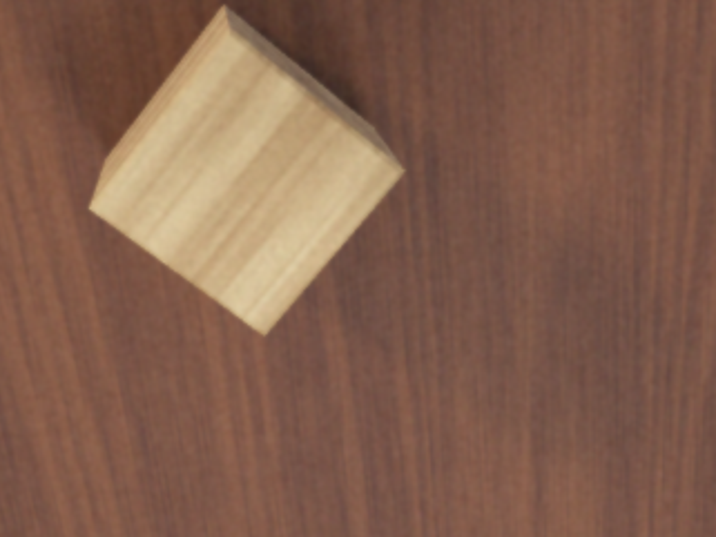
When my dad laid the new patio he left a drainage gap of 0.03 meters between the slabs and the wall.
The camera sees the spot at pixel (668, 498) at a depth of 0.24 meters.
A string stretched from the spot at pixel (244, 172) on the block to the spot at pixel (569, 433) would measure 0.1 meters.
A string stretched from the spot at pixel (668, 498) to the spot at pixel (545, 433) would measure 0.03 meters.
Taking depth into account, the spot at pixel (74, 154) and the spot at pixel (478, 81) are 0.07 meters apart.
